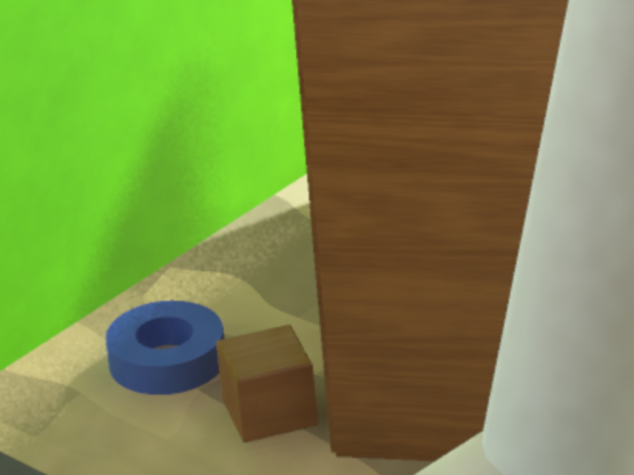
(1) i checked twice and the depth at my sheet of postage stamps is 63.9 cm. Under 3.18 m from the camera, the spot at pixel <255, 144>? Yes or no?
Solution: yes
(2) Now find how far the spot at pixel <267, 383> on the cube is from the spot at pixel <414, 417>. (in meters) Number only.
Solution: 0.08
